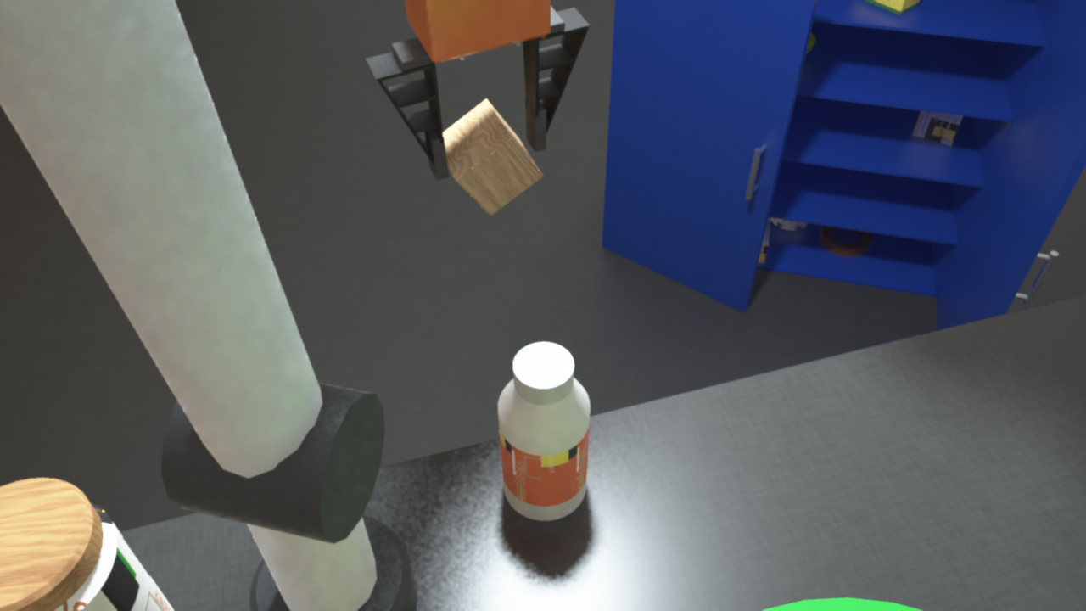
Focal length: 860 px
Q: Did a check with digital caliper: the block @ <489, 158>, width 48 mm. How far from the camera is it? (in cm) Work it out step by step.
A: Real size = 4.8 cm (from the question)
Endpoints: (457, 182), (516, 135)
Size in pixels = sqrt((516 - 457)^2 + (182 - 135)^2) = 75 px
Distance from the camera = focal length * real size / size in pixels = 860 * 4.8 / 75 = 55.0 cm
